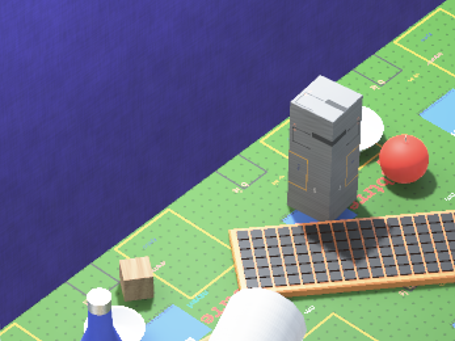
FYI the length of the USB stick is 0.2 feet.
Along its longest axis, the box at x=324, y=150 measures 0.7 feet.
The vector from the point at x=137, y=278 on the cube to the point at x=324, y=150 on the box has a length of 1 foot.
